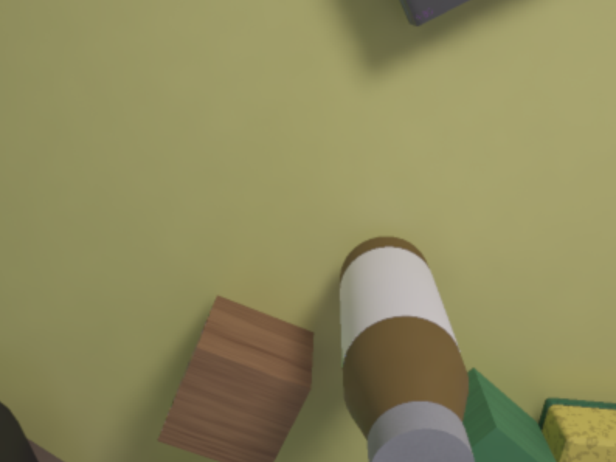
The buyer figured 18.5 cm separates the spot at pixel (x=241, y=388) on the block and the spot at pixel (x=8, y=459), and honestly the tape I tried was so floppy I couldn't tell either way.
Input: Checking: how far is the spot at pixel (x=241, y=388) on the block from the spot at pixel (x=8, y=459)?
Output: about 13.7 cm
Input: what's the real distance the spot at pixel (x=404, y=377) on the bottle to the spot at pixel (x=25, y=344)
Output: about 21 cm
